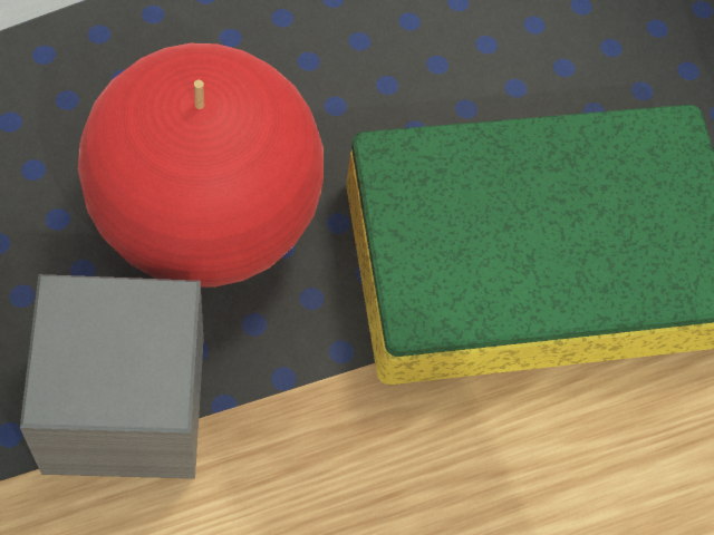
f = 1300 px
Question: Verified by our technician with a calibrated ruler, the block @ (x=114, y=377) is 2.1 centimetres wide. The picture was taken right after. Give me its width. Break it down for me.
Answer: True size = 2.1 cm, as given
No estimate is needed, so the answer is 2.1 cm.
